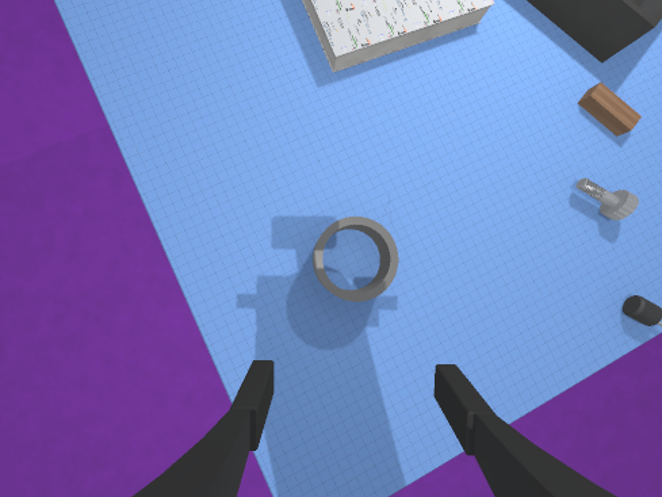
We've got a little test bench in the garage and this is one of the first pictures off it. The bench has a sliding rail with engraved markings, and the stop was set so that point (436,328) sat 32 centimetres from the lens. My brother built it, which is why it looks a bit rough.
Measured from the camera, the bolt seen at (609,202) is 32.5 centimetres away.
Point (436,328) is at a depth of 32 centimetres.
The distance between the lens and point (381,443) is 31 centimetres.
